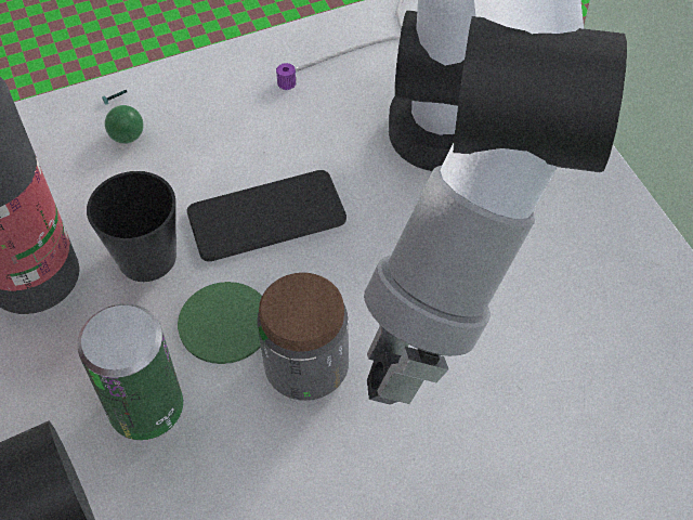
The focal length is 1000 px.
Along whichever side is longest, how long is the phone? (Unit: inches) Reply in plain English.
5.8 in, roughly.

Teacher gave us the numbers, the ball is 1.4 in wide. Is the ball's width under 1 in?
No.

